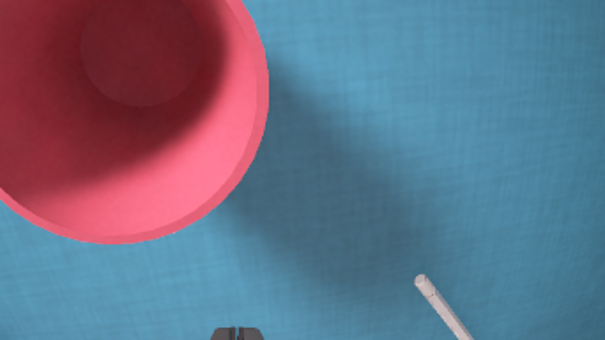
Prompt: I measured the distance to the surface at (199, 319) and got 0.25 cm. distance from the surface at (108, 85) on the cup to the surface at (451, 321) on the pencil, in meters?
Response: roughly 0.25 meters

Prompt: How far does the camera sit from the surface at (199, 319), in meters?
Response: That 0.25 cm doesn't fit this picture. I'd estimate 0.25 meters.

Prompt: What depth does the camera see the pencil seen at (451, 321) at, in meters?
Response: roughly 0.28 meters

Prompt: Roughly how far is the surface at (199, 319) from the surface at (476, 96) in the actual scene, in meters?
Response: roughly 0.2 meters

